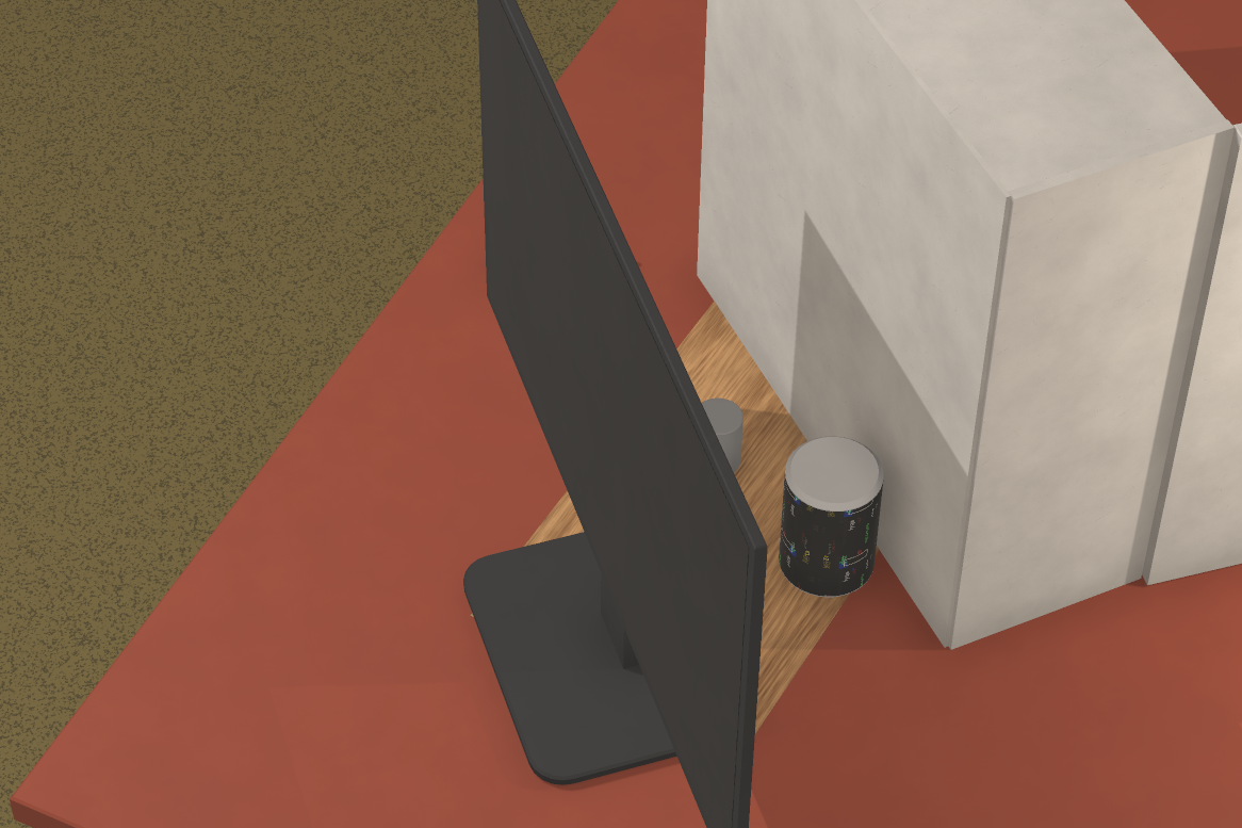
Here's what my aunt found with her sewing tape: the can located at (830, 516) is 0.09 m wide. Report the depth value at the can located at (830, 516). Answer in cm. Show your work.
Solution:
Physical span = 9.0 cm (from the question)
Opposite edges: (782, 511), (878, 521)
Span in pixels = sqrt((878 - 782)^2 + (521 - 511)^2) = 97 px
Focal length ≈ 3160 px
Distance = focal length * physical span / span in pixels = 3160 * 9.0 / 97 = 293.2 cm
